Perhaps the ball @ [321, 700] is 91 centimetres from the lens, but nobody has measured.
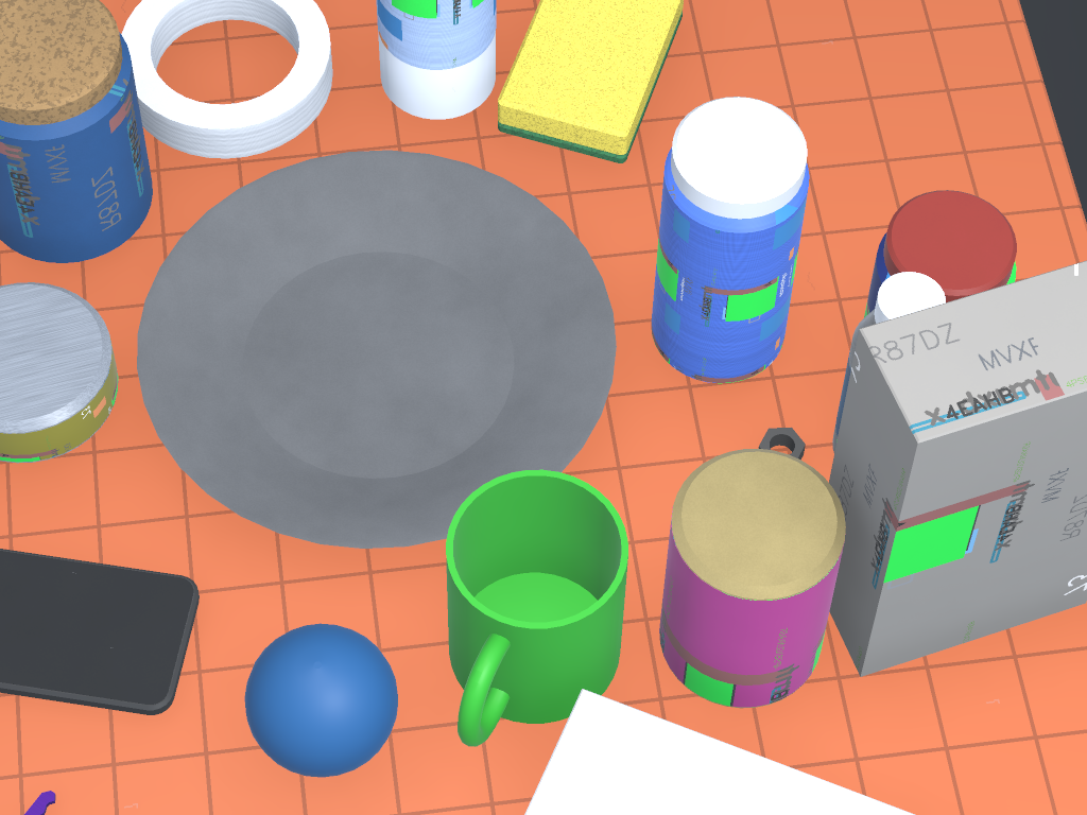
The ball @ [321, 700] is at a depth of 117.5 centimetres.
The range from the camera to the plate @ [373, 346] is 134.3 centimetres.
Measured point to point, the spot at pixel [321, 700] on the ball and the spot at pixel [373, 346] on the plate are 22.8 centimetres apart.
